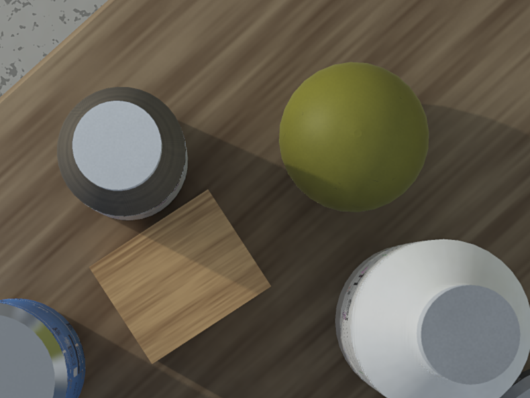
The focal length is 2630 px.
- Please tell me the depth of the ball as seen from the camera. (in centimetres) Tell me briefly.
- Looks like 96.7cm.
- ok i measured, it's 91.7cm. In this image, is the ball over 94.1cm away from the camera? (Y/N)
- N
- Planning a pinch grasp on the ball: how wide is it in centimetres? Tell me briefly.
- 5.3cm wide.
